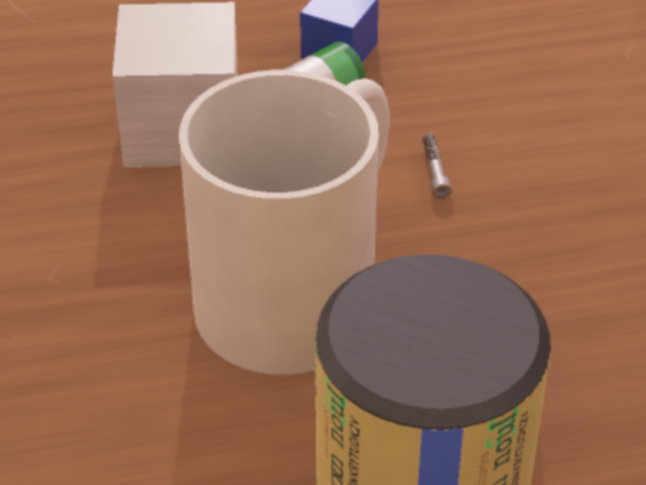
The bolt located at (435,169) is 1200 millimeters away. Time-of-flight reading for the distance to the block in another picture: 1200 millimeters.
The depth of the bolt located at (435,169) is 1200 millimeters.
